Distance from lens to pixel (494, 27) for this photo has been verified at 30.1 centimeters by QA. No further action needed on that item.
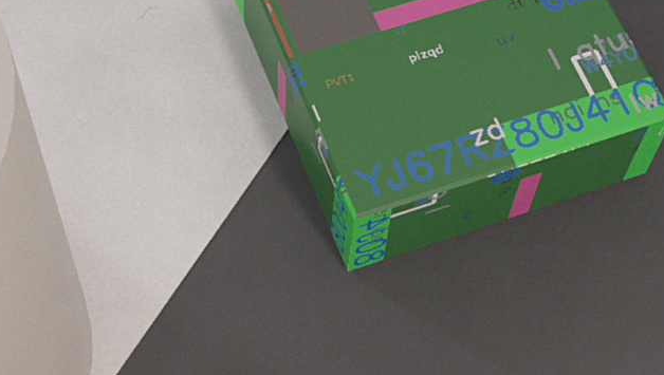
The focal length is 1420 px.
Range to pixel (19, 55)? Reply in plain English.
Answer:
32.4 centimeters from the camera.
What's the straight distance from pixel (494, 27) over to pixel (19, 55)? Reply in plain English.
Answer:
Straight line: 10.8 centimeters.
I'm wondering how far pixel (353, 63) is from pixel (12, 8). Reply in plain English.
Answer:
Straight line: 8.7 centimeters.
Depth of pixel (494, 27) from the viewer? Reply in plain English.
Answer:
It's 30.1 centimeters.
